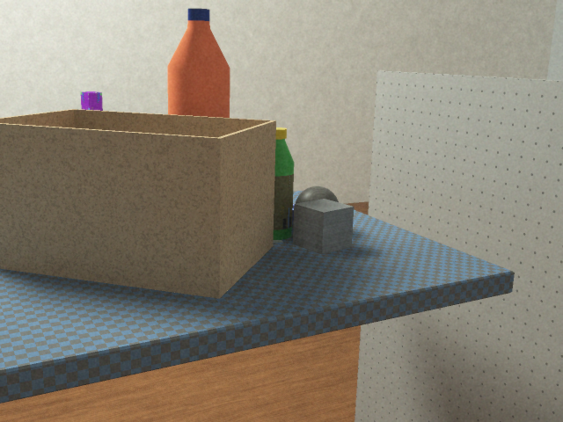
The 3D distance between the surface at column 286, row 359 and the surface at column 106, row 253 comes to 185.2 cm.
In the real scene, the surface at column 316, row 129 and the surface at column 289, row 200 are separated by 400.6 cm, point to point.
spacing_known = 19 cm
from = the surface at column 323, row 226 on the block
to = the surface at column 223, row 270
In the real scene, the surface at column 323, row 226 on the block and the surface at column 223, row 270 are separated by 19 cm, point to point.
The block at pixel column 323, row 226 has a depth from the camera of 80.5 cm.
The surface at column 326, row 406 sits 210.6 cm from the camera.
